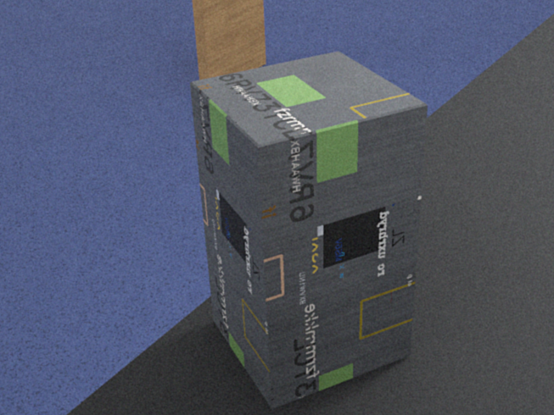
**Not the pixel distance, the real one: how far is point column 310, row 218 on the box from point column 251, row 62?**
2.685 m

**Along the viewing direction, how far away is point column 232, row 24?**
2.773 m

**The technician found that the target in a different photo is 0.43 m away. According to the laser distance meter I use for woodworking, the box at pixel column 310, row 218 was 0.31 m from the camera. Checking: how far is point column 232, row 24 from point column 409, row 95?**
2.534 m

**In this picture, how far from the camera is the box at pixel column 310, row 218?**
0.31 m

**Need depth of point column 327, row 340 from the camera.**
0.348 m

